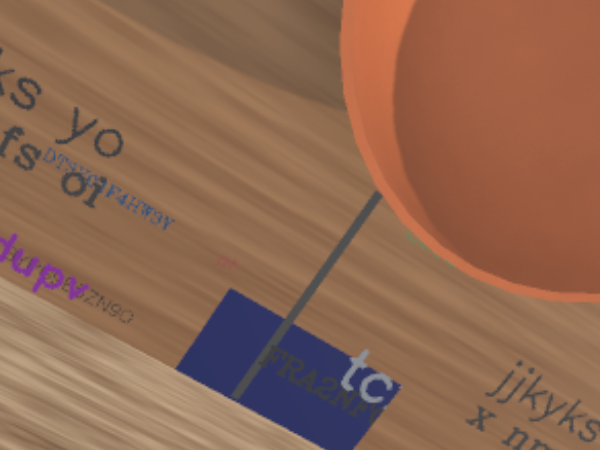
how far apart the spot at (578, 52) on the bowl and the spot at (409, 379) 5.5 inches
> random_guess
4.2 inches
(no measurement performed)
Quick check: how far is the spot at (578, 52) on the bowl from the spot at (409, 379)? 5.5 inches
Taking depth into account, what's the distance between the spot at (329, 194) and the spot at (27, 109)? 4.4 inches
